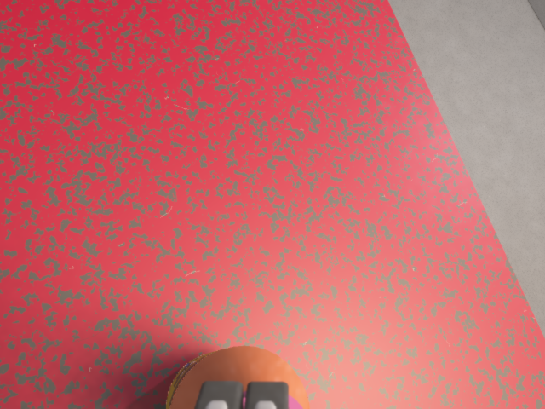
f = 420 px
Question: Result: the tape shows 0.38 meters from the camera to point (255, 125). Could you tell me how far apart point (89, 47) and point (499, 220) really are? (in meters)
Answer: 1.322 meters

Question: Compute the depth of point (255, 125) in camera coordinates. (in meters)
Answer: 0.38 meters

